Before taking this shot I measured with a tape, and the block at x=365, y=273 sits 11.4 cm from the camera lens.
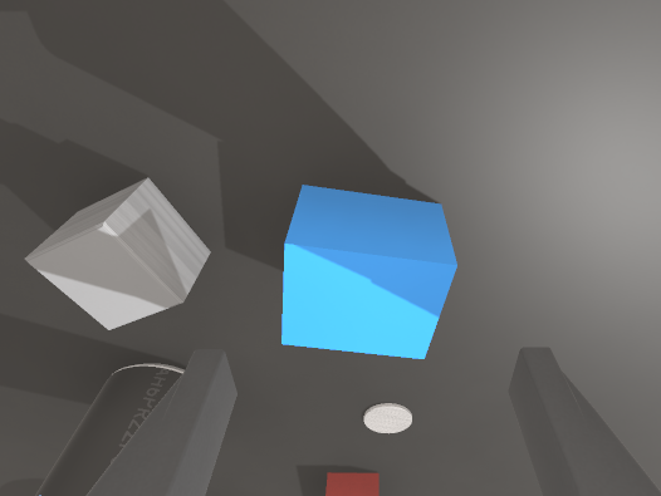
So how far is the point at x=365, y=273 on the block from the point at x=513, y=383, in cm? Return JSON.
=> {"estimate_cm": 5}
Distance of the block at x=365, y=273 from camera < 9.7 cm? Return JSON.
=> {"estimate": false}
